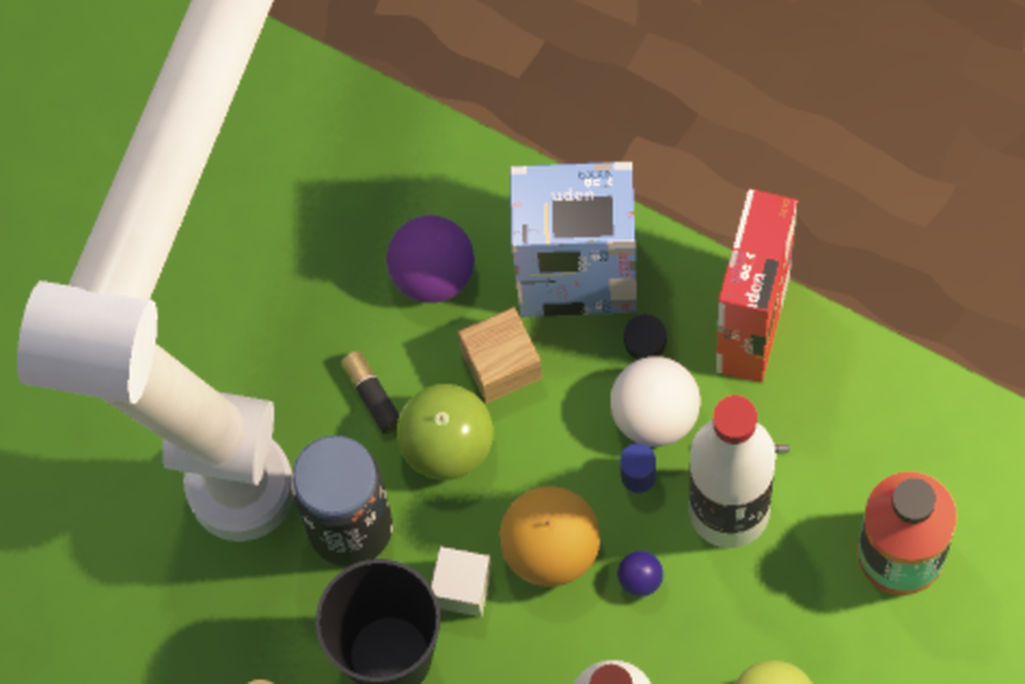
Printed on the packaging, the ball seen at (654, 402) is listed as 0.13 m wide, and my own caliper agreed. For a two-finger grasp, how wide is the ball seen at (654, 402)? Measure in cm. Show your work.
Physical span ~ 13.0 cm, as given
Answer: 13.0 cm
